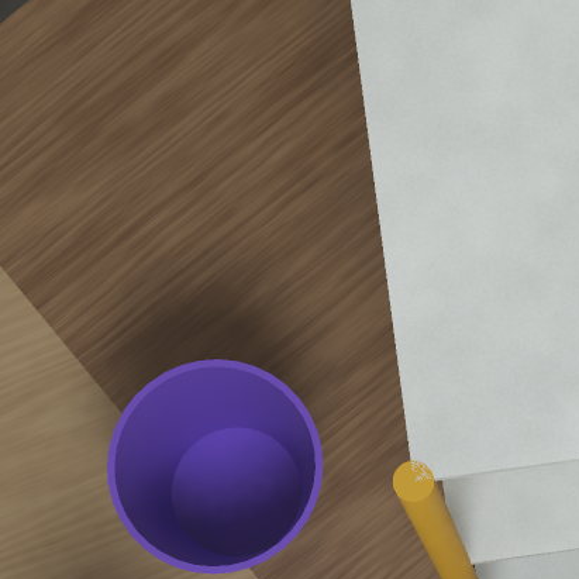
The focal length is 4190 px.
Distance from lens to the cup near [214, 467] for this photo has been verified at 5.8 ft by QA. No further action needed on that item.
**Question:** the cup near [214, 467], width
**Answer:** 0.3 ft

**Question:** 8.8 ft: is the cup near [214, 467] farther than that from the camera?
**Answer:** No

